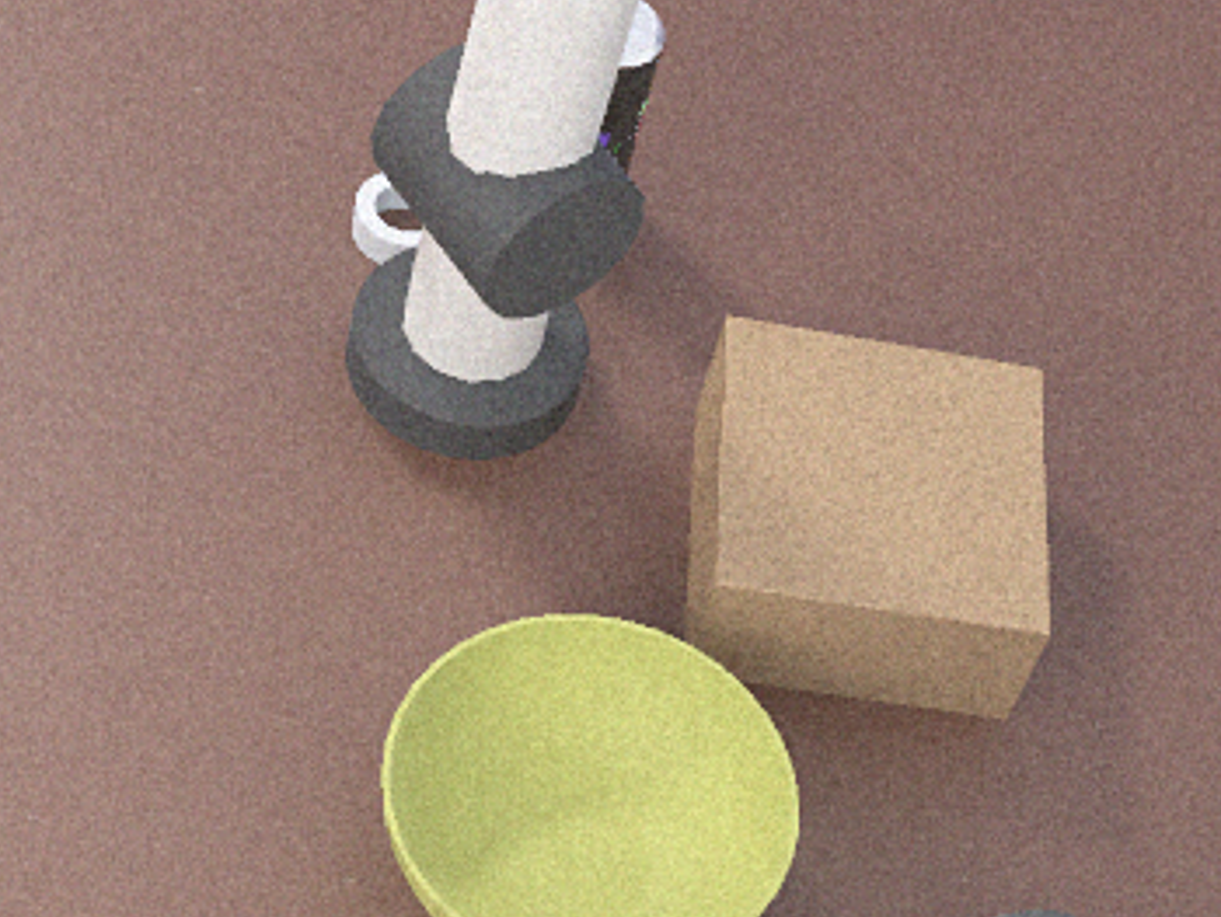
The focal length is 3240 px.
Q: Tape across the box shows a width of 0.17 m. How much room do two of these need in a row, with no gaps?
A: 0.34 m
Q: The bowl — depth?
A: 1.48 m
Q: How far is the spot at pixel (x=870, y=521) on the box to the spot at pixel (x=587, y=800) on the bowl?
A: 0.19 m
